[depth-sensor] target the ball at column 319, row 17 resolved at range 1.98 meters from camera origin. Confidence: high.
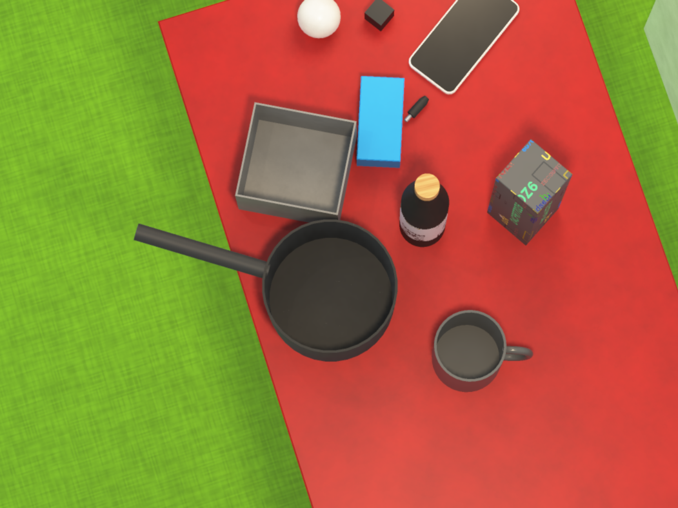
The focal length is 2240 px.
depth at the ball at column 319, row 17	1.98 meters
